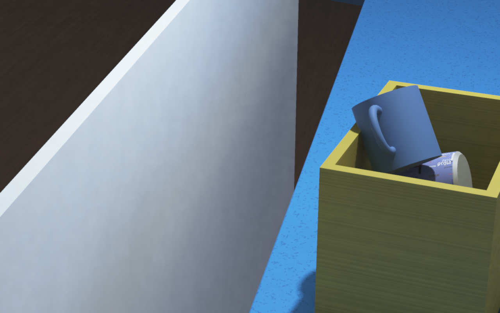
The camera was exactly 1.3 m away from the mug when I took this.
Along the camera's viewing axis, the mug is 1.3 m out.
